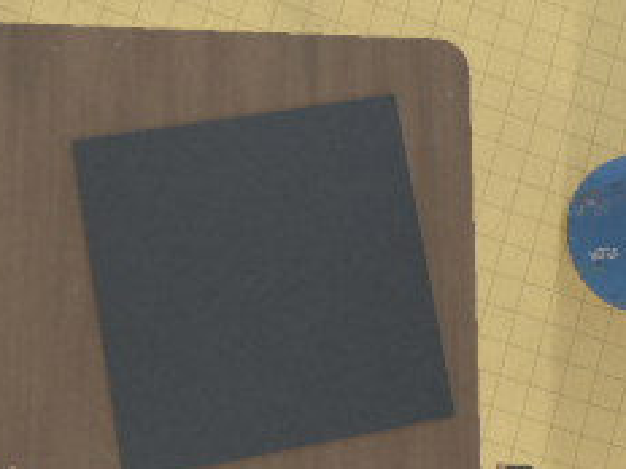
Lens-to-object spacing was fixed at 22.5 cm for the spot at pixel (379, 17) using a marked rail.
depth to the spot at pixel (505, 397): 22.4 cm
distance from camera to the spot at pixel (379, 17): 22.5 cm
